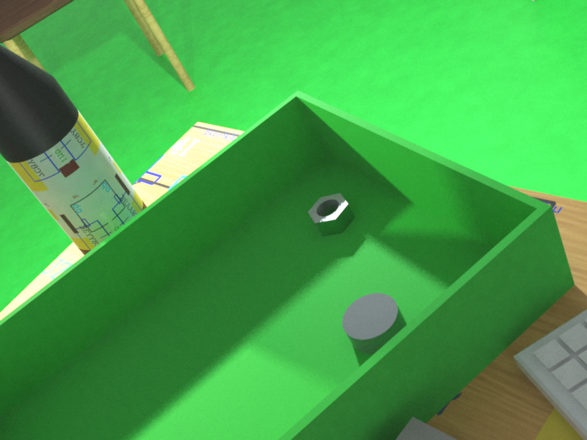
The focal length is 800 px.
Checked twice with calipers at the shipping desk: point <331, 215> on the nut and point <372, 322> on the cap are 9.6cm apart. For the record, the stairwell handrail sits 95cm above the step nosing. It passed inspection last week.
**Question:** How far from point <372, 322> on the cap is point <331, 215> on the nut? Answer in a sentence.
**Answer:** The 3D distance between point <331, 215> on the nut and point <372, 322> on the cap comes to 9.6cm.

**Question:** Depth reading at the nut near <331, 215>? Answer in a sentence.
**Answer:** Relative to the camera, the nut near <331, 215> sits at a depth of 48.7cm.

